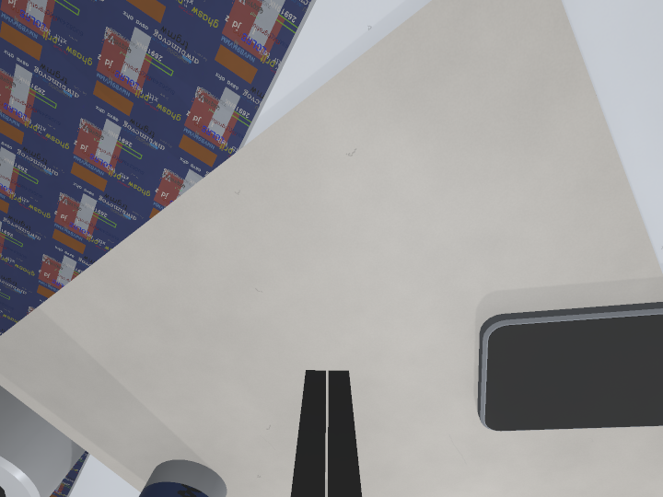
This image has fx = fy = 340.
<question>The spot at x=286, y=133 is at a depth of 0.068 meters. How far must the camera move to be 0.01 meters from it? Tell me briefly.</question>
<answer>That would be 0.058 meters.</answer>
